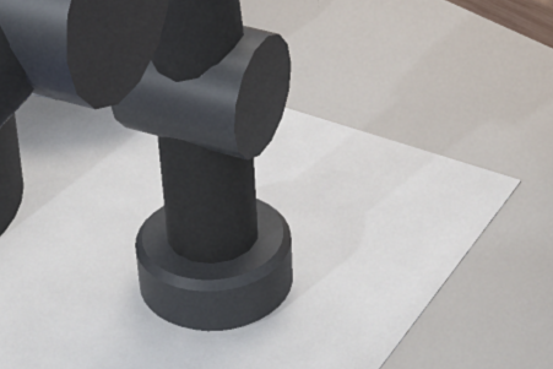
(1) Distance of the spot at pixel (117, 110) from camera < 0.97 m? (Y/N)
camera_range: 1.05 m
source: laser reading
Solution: N
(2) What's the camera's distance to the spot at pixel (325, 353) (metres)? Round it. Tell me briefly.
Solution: The camera is 1.1 m from the spot at pixel (325, 353).
